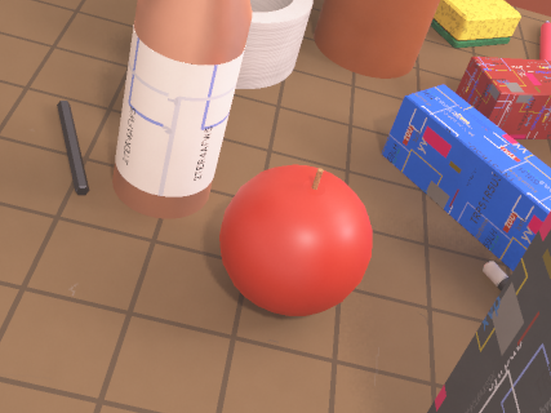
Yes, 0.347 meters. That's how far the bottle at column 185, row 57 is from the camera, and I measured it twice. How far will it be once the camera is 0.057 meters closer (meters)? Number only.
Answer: 0.29
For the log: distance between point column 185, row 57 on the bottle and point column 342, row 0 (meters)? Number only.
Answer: 0.221
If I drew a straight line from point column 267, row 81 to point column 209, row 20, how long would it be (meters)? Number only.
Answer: 0.18
